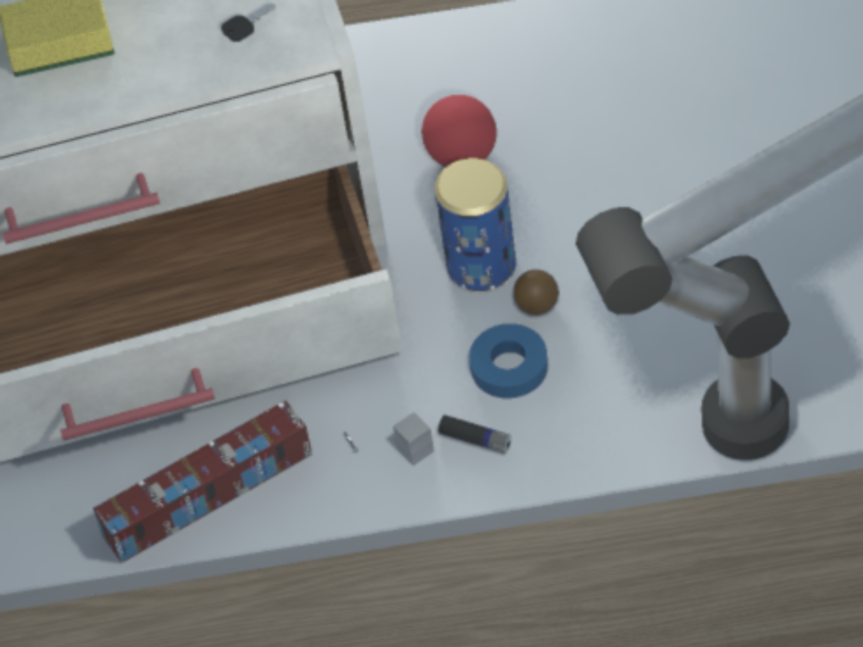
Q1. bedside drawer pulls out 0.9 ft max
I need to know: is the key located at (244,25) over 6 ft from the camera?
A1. Yes.

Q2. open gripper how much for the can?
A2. 0.2 ft.

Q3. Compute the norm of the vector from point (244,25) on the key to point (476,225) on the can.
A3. 0.9 ft.

